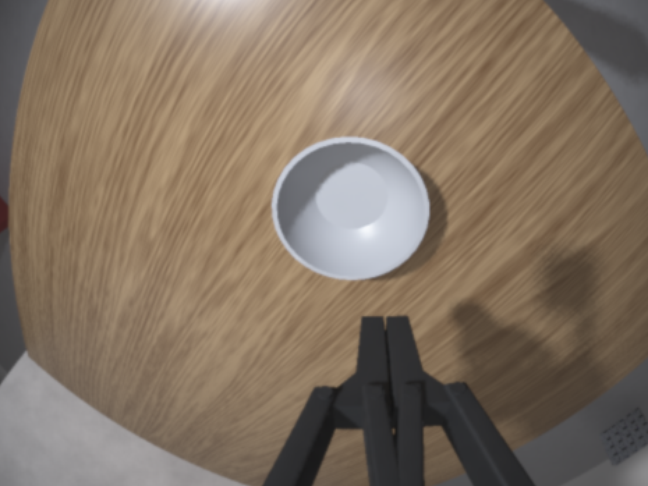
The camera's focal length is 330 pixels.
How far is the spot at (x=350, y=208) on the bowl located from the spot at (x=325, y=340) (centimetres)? 13.8
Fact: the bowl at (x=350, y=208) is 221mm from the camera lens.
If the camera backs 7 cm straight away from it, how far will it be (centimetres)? 29.1
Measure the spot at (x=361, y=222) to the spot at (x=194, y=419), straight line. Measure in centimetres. 41.9
